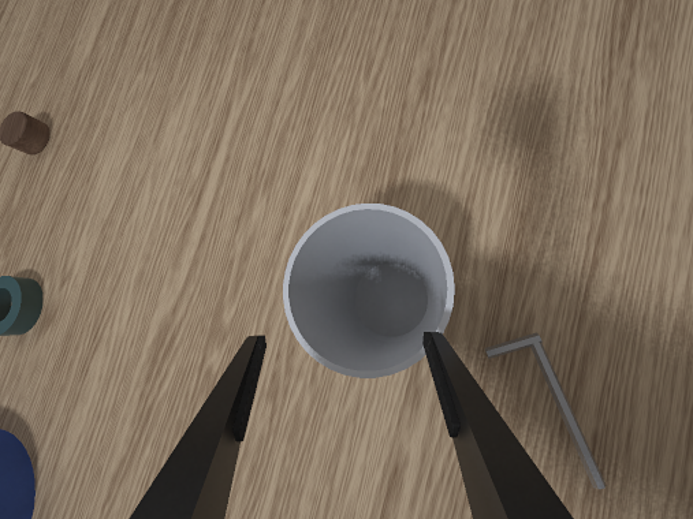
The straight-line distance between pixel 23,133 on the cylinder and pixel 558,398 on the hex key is 20.4 inches.
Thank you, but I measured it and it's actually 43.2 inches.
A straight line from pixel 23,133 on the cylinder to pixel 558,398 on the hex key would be 43.2 inches long.
